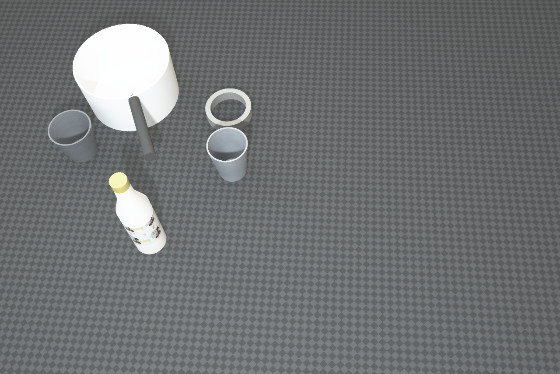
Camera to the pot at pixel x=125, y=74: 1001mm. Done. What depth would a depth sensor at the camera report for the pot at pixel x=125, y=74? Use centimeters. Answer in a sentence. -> The distance from the camera to the pot at pixel x=125, y=74 is 100.1 cm.
